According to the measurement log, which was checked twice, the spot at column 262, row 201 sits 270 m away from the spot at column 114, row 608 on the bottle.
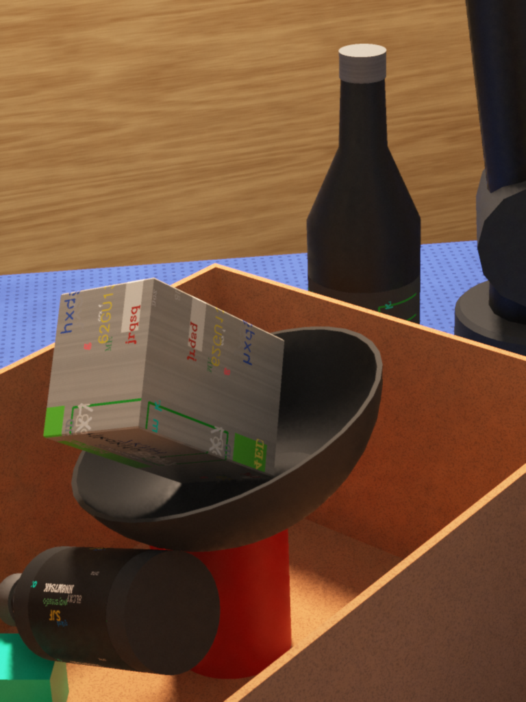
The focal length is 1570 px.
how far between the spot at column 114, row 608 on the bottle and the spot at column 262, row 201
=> I think there's been a mix-up: it looks like 271.5 cm, not 270 m.
